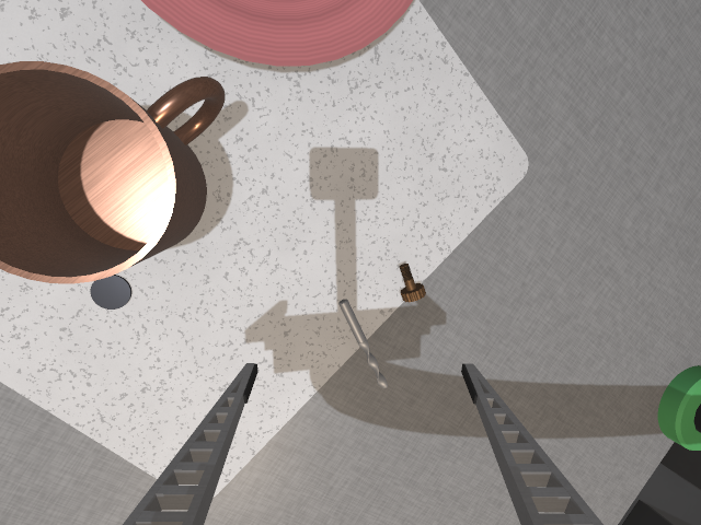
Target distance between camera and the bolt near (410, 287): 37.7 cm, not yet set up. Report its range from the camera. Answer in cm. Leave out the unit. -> 28
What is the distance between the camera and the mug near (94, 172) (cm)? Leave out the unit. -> 22.5
